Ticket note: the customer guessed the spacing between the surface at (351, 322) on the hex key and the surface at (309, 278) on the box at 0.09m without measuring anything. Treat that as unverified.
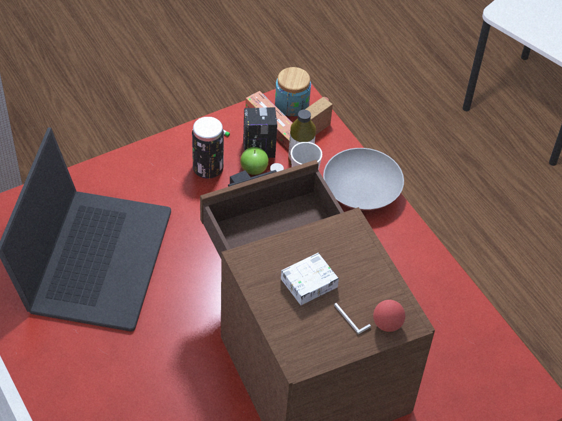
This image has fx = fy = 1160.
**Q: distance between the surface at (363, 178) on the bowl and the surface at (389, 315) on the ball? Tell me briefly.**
roughly 0.72m

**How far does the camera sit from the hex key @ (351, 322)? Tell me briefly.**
Approximately 2.15m.

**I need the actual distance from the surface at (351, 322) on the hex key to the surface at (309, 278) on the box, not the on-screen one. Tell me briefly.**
Looks like 0.11m.

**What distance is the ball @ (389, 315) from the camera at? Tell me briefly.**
The camera is 2.1m from the ball @ (389, 315).

